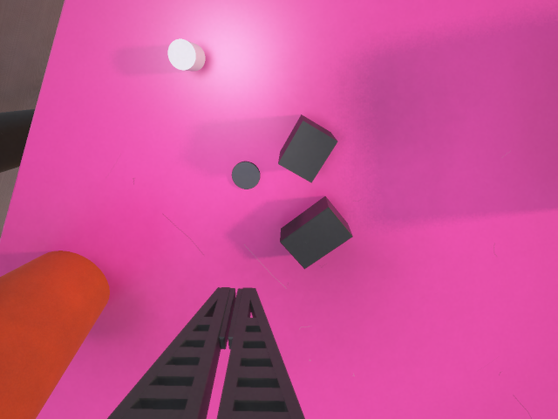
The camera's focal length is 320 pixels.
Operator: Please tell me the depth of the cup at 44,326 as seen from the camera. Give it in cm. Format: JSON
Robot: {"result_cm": 17.7}
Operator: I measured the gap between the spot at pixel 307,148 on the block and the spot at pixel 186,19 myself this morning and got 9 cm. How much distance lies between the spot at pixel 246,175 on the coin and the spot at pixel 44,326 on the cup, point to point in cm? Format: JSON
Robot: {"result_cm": 13}
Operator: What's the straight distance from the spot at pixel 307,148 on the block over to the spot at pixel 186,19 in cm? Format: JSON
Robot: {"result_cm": 9}
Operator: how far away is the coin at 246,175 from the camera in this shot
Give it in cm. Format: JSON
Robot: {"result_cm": 18.9}
